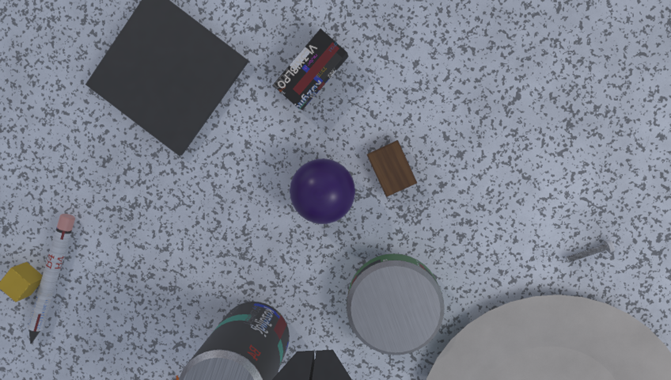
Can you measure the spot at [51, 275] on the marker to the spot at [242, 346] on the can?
about 0.226 meters

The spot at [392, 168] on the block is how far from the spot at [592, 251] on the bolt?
about 0.192 meters

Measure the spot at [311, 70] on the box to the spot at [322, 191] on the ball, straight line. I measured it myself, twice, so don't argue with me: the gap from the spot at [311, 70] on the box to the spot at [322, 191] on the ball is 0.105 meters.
0.105 meters

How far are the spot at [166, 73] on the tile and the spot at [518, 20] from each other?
about 0.314 meters

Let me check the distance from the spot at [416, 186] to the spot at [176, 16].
about 0.263 meters

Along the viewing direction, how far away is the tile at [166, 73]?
about 0.481 meters

